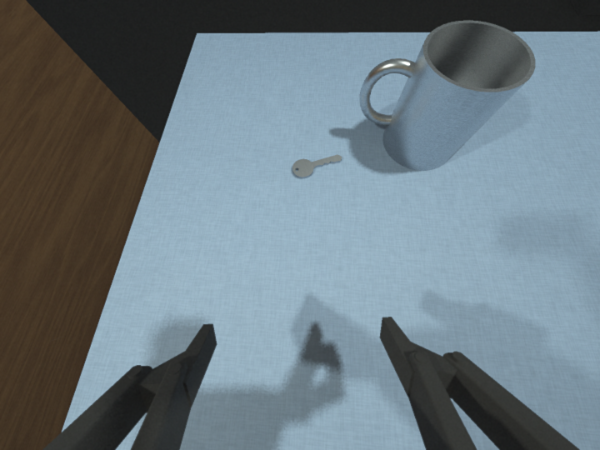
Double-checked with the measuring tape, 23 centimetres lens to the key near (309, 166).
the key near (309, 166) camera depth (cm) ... 23
